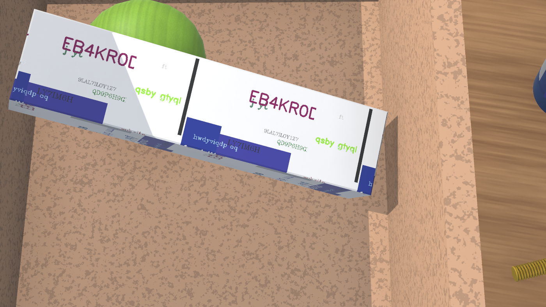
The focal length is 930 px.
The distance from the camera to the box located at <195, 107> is 50 cm.
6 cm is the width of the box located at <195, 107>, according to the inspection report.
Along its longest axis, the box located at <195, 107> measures 22 cm.
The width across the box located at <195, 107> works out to 6 cm.
